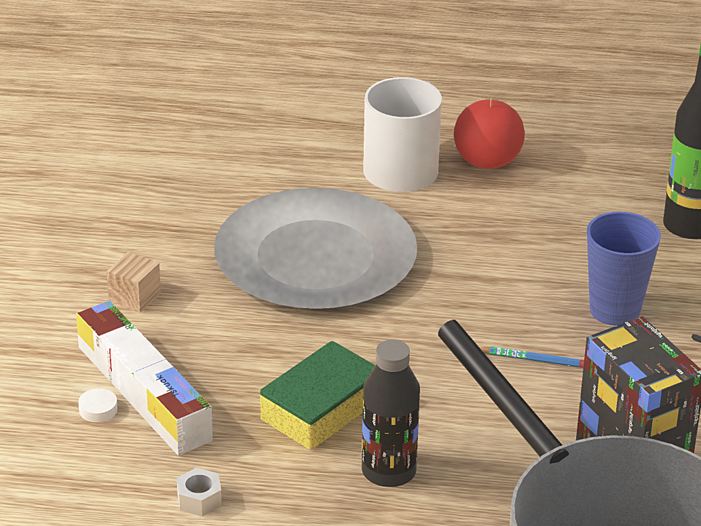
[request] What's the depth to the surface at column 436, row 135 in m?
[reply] 2.31 meters
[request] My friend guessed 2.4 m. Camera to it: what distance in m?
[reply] 2.31 meters
